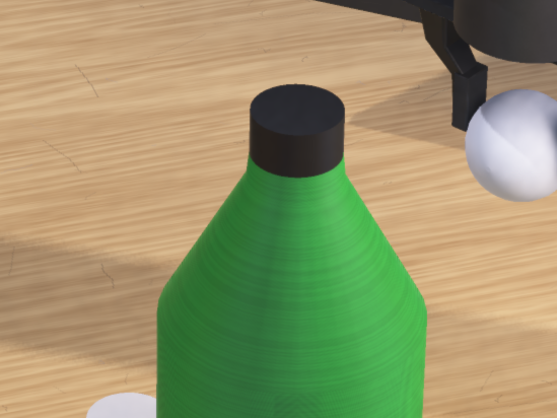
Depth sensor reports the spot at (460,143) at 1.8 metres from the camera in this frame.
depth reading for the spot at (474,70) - 1.5 metres
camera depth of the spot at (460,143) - 1.8 metres
